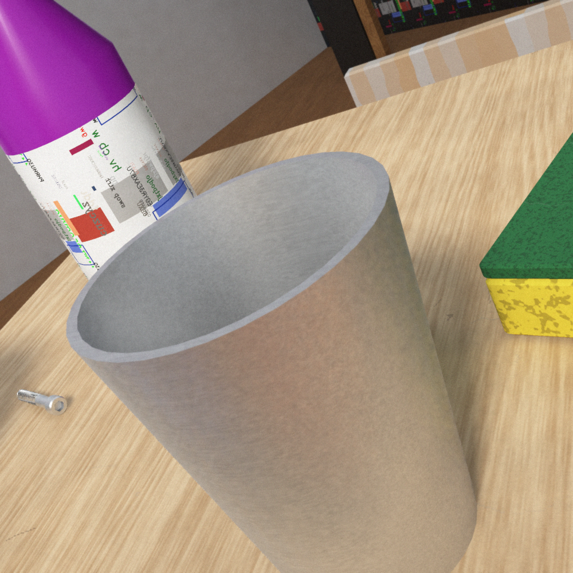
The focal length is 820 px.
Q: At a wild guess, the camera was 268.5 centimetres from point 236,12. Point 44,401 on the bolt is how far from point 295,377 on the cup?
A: 25.2 centimetres
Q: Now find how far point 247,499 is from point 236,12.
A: It's about 365 centimetres.
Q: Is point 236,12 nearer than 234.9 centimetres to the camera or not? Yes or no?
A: no
